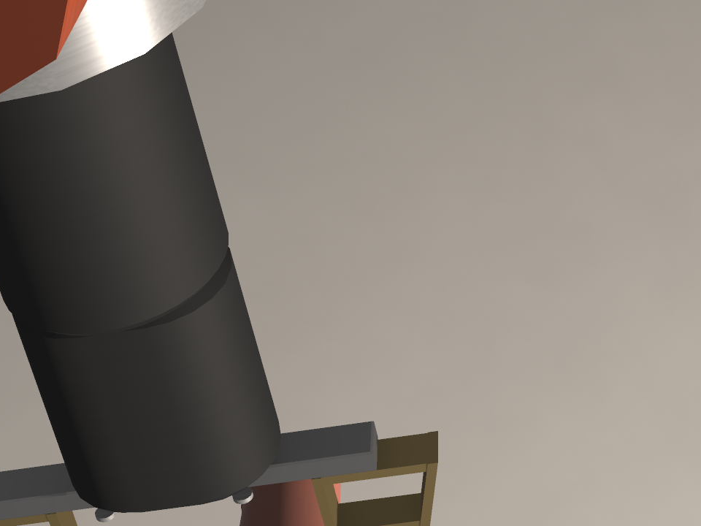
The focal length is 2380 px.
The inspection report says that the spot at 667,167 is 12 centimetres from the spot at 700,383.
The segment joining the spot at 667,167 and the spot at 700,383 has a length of 12 centimetres.
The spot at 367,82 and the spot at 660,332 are 20 centimetres apart.
